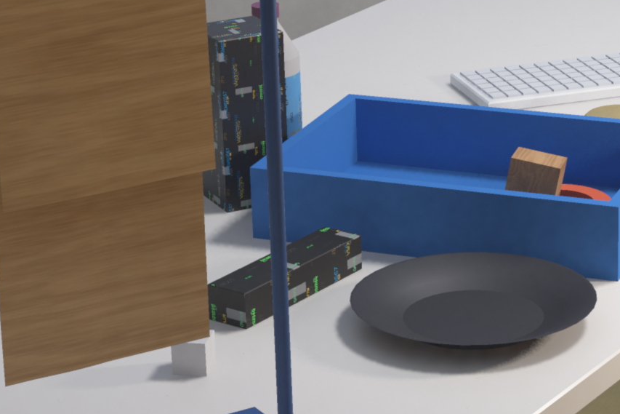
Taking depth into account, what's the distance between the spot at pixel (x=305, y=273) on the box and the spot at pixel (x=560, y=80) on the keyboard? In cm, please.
It comes to 69 centimeters.

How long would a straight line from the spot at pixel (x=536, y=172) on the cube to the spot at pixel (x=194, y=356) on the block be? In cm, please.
The distance is about 45 centimeters.

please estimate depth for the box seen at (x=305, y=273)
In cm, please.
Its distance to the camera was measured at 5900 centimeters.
I think there's been a mix-up: it looks like 218 centimeters, not 5900 centimeters.

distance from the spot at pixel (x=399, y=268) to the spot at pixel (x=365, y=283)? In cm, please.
Roughly 5 centimeters.

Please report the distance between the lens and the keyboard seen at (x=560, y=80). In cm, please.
About 277 centimeters.

